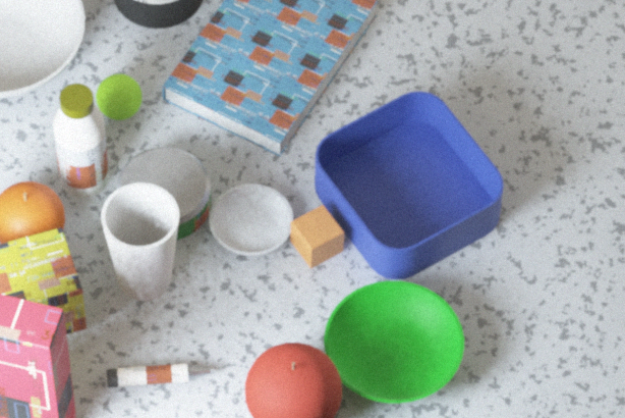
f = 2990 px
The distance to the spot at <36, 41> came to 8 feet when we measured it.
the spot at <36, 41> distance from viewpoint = 8 feet
